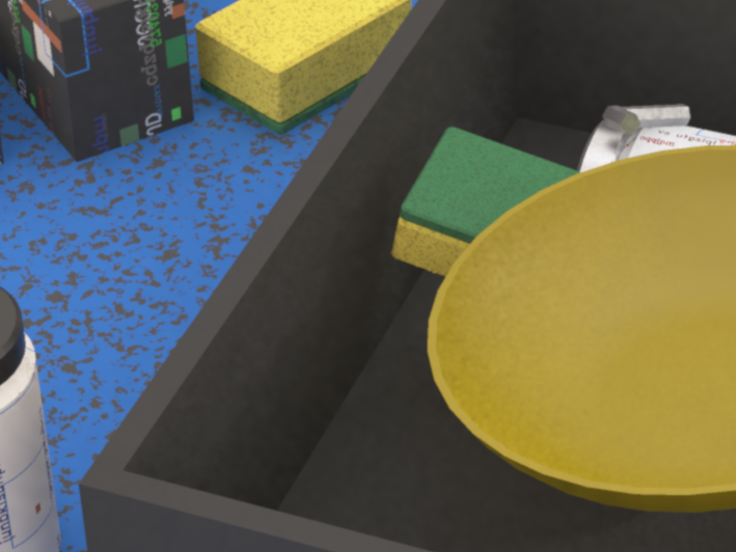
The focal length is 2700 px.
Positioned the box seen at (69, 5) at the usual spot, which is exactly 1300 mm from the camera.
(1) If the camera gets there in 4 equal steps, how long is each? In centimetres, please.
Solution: 32.5 cm
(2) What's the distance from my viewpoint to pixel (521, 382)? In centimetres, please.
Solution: 106.7 cm
